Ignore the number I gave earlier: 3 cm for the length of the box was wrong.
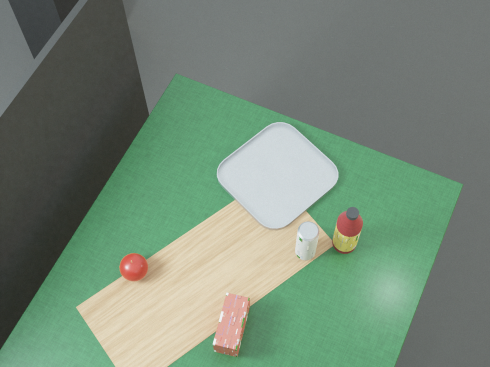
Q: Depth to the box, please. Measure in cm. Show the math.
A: Actual span ≈ 14.2 cm
Edges: (224, 353), (238, 295)
Span in the image = sqrt((238 - 224)^2 + (353 - 295)^2) = 60 px
Focal length ≈ 720 px
Distance = focal length * actual span / span in the image = 720 * 14.2 / 60 = 170.4 cm
